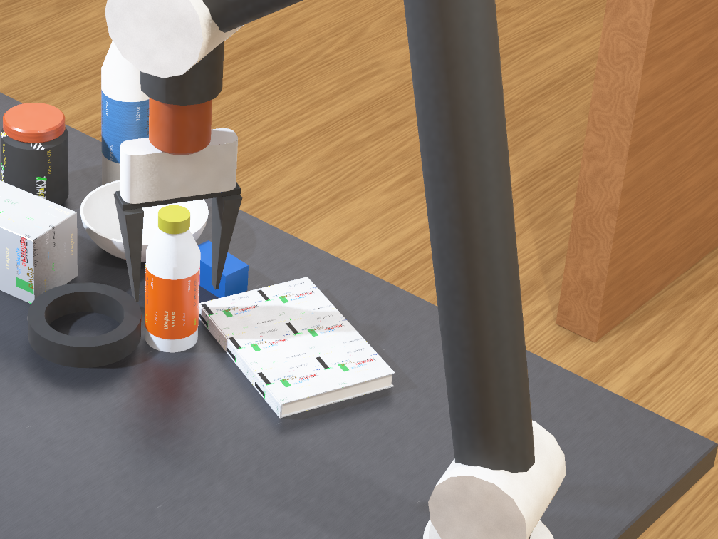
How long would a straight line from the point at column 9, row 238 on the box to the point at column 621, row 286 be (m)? 1.5
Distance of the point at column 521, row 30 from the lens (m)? 4.1
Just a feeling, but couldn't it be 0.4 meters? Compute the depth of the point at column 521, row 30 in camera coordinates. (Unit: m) 4.1
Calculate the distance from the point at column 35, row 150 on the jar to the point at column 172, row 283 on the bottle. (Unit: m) 0.3
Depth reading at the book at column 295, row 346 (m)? 1.8
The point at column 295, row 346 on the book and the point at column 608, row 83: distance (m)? 1.2
